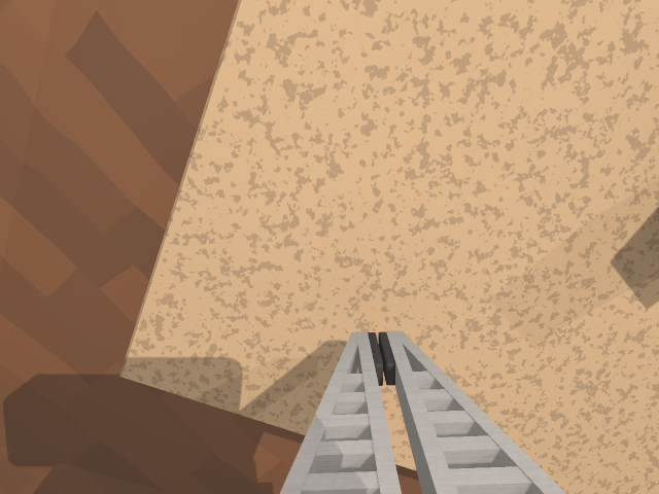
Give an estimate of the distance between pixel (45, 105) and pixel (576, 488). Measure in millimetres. Approximately 217 mm.
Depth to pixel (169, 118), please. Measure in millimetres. Looks like 139 mm.
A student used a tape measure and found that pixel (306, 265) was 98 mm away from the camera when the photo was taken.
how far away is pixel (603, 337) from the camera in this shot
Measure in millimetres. 107 mm.
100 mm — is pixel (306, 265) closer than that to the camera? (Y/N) Y
